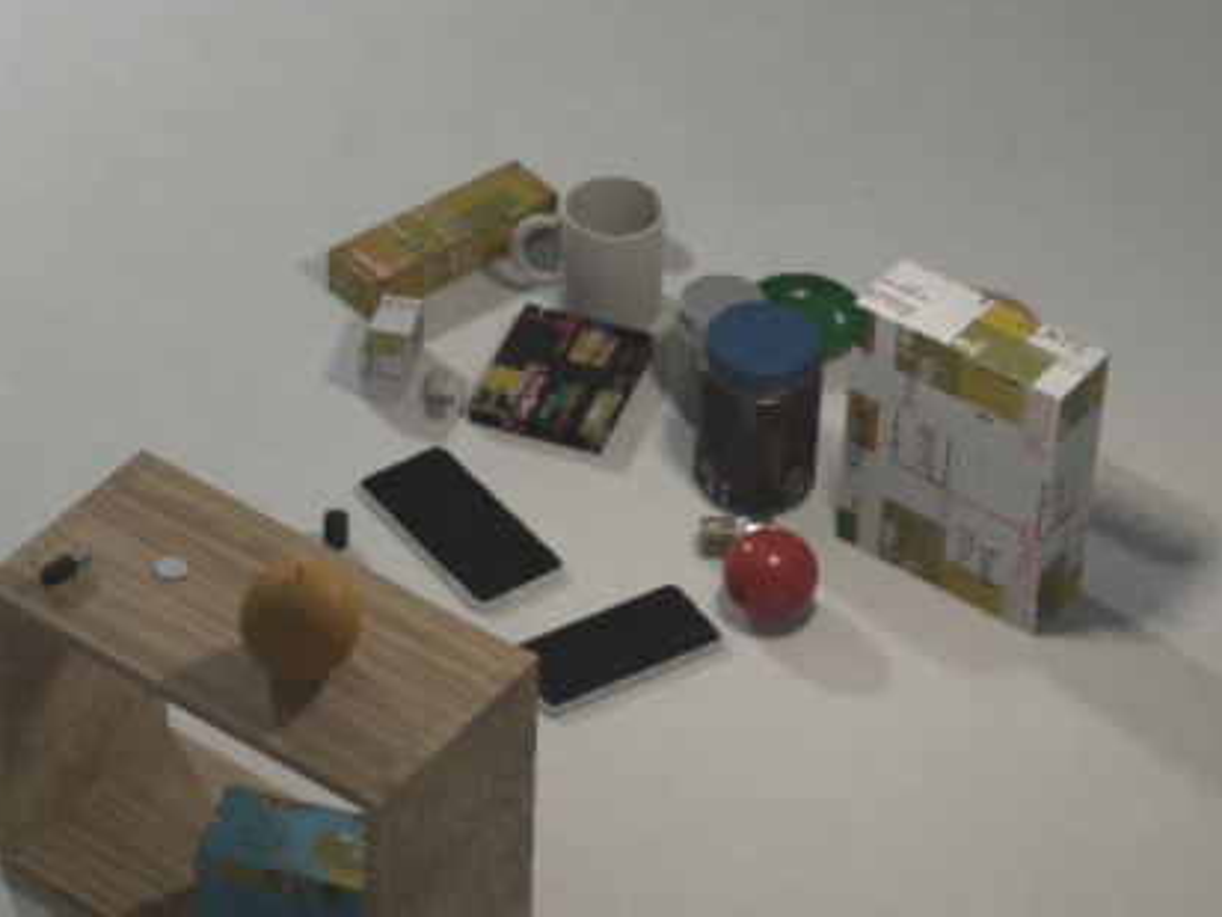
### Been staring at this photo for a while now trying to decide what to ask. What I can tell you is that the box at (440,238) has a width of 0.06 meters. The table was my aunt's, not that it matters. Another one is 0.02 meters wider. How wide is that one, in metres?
0.08

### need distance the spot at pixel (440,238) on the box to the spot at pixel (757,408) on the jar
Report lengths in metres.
0.35

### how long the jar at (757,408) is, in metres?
0.15

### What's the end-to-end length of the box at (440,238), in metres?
0.18

